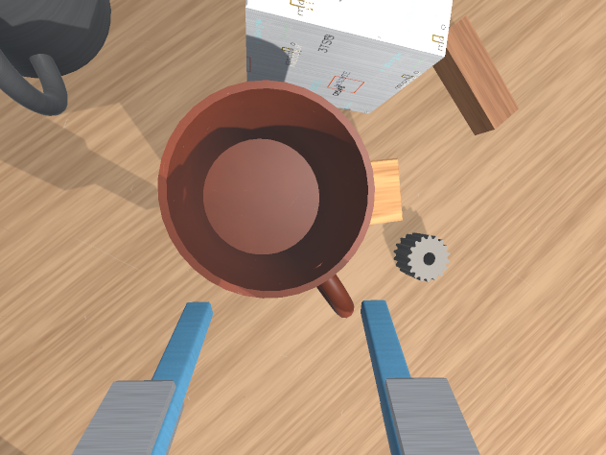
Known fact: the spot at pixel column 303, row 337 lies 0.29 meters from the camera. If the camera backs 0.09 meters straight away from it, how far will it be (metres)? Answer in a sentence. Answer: Going by the figure you gave, it's 0.38 meters.
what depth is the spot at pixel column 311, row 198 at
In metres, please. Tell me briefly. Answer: 0.274 meters from the camera.
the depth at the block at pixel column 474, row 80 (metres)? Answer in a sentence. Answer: The camera is 0.274 meters from the block at pixel column 474, row 80.
